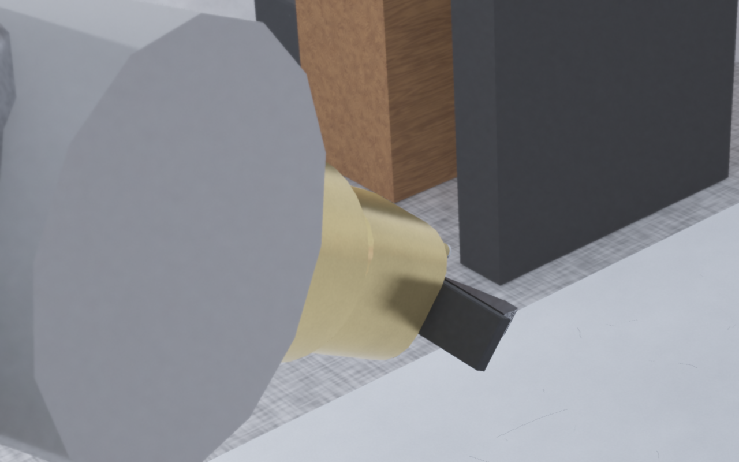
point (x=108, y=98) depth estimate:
0.313 meters
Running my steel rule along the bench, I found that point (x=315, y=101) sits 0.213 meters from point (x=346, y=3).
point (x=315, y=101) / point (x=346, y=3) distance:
0.213 meters
